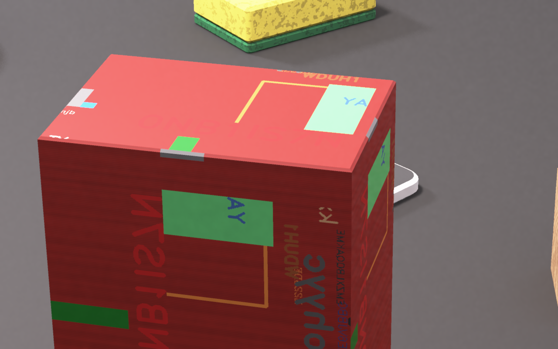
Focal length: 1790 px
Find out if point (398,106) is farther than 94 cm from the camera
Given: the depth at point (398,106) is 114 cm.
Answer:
Yes
